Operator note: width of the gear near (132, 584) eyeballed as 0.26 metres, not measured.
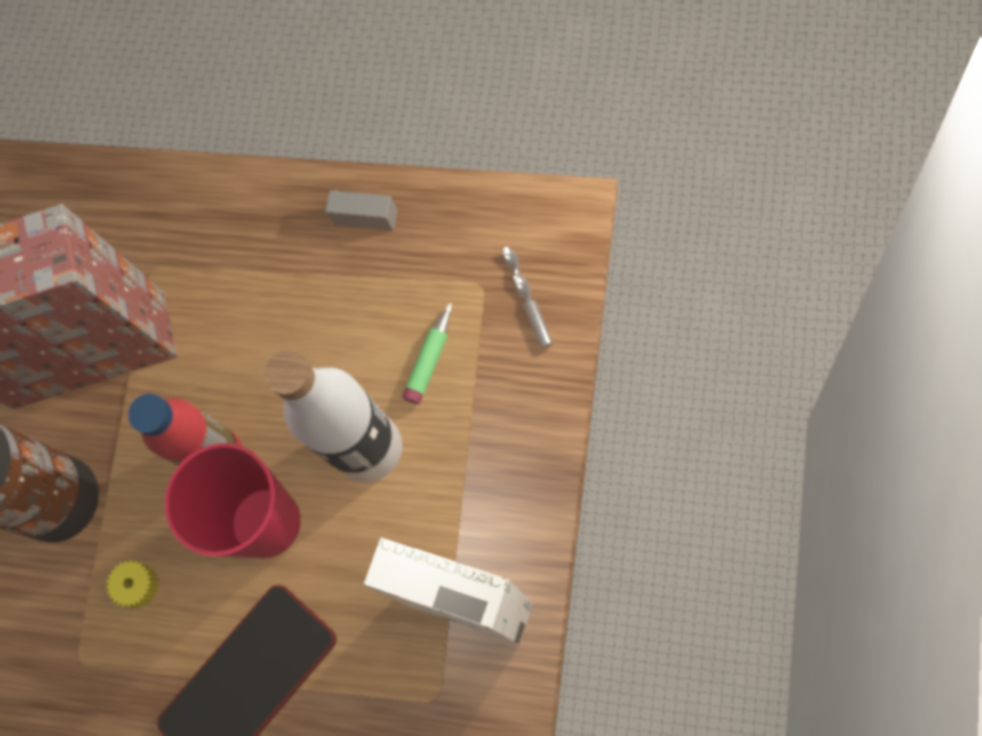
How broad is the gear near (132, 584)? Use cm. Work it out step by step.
Depth: about 101.3 cm
Opposite edges: (109, 576), (155, 592)
Apparent size = sqrt((155 - 109)^2 + (592 - 576)^2) = 49 px
Focal length: about 1230 px
Actual size = depth * apparent size / focal length = 101.3 * 49 / 1230 = 4.0 cm
